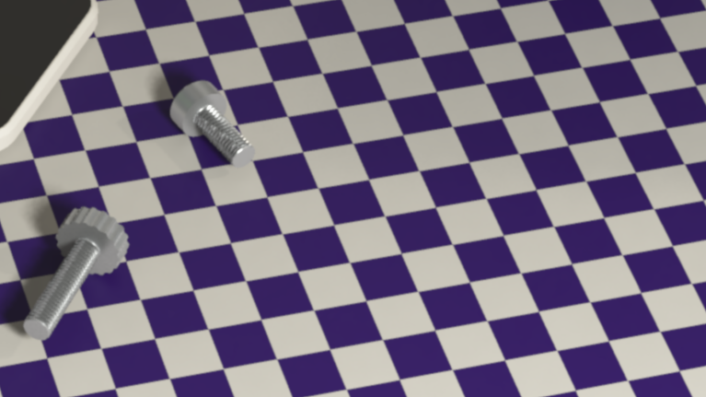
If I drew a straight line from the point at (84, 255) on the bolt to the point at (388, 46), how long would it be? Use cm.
13.5
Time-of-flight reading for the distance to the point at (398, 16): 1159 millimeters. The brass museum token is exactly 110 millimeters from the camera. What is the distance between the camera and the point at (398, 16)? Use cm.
115.9
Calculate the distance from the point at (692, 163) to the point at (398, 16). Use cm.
10.2
